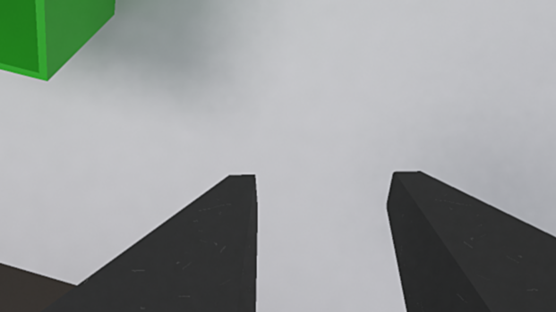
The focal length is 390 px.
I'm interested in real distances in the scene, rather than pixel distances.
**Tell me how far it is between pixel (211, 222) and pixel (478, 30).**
Measured in 3D, the distance from pixel (211, 222) to pixel (478, 30) is 239 mm.

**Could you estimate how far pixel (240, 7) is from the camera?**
Measured from the camera, pixel (240, 7) is 234 mm away.

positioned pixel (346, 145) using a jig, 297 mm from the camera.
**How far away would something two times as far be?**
Going by the figure you gave, it's 594 mm.

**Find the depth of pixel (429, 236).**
The distance from the camera to pixel (429, 236) is 70 mm.

